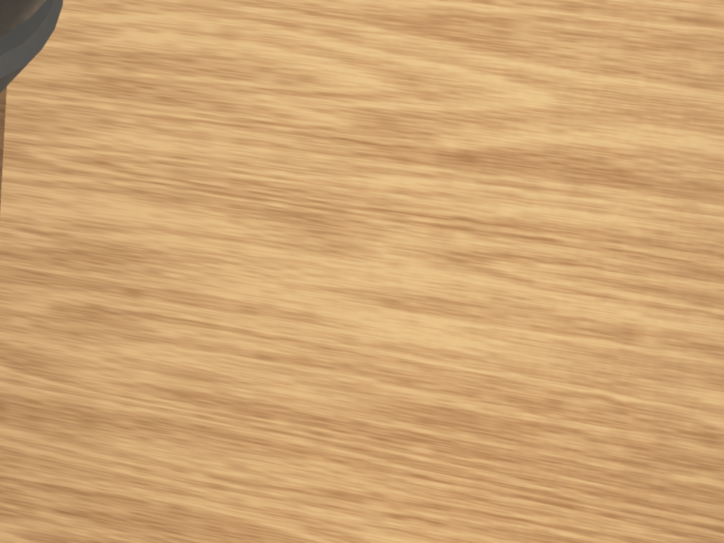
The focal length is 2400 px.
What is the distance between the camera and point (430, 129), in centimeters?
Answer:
59.1
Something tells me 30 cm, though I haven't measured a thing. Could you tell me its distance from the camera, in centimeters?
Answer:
59.1
